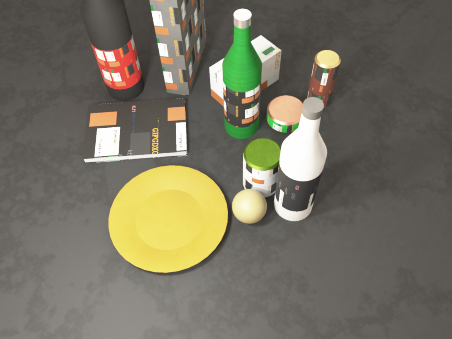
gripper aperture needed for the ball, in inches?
Just about 2.5 inches.
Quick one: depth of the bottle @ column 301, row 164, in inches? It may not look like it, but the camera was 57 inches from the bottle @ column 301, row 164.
That's 57 inches.
